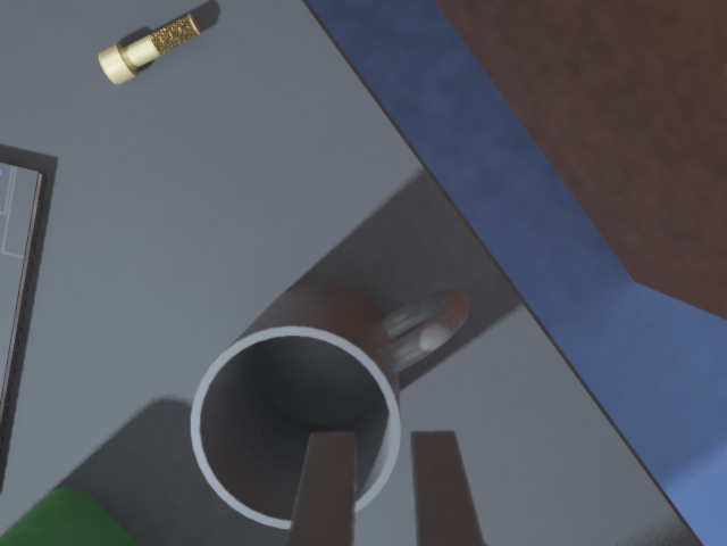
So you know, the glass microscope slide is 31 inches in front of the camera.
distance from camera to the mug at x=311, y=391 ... 13 inches
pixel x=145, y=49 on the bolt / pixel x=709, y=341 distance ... 47.7 inches
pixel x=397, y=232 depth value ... 12.7 inches
